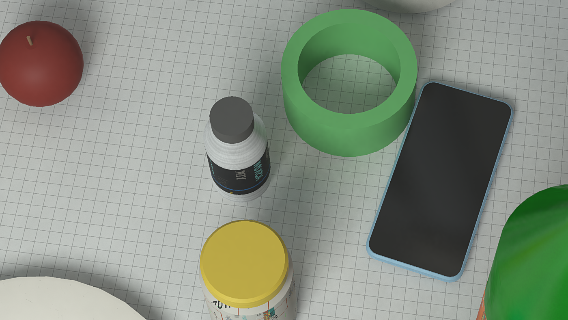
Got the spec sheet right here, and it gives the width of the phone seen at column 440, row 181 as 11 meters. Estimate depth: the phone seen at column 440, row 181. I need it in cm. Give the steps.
11 meters can't be right, so I'll go by the picture.
Real size ≈ 7.2 cm
Opposite edges: (393, 165), (487, 195)
Size in pixels = √((487 - 393)² + (195 - 165)²) = 99 px
Focal length ≈ 1320 px
Depth = focal length · real size / size in pixels = 1320 · 7.2 / 99 = 96.0 cm
